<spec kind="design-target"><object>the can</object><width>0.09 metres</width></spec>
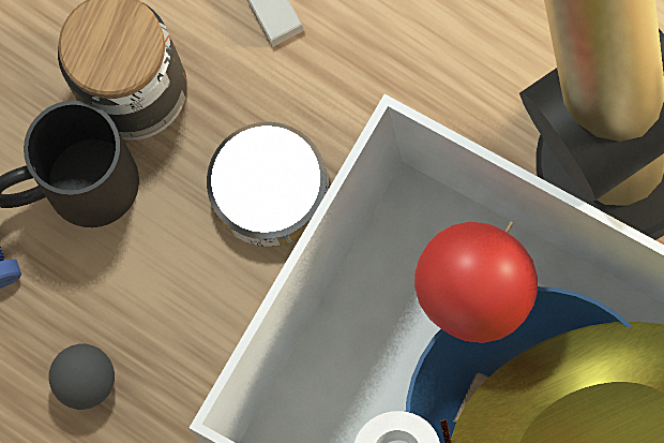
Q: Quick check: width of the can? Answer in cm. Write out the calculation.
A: Depth: about 287.5 cm
Edge pixels: (214, 152), (315, 211)
Span in pixels = sqrt((315 - 214)^2 + (211 - 152)^2) = 117 px
Focal length: about 4060 px
Real span = depth * span in pixels / focal length = 287.5 * 117 / 4060 = 8.3 cm
